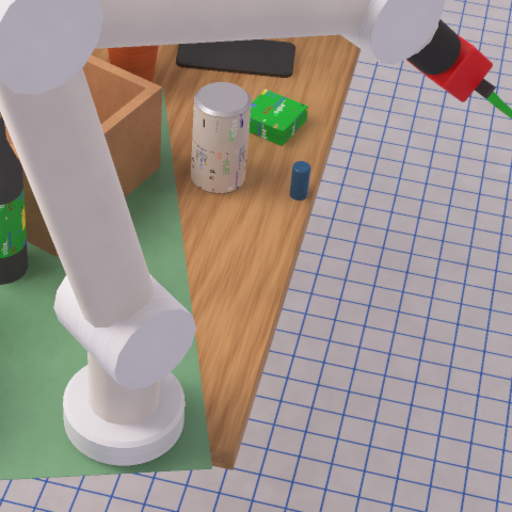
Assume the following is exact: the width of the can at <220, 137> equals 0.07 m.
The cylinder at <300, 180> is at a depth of 1.73 m.
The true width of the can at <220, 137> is 0.07 m.
